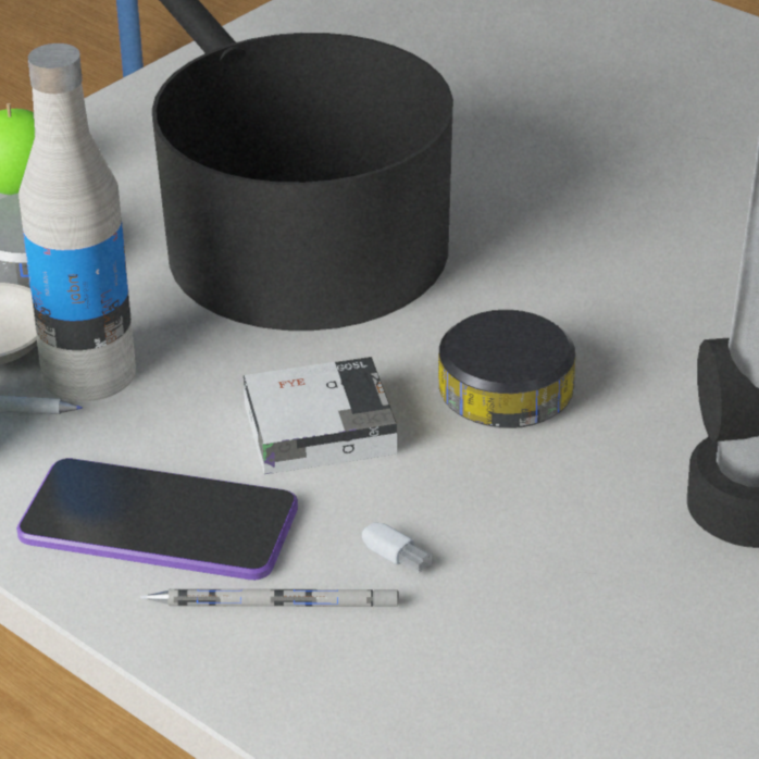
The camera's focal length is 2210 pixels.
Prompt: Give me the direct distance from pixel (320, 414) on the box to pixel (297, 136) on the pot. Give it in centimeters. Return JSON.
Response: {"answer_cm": 31}

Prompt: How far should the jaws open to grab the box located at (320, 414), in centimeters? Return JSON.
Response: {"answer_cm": 8}

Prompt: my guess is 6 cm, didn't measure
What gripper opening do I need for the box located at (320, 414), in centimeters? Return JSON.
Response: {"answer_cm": 8}

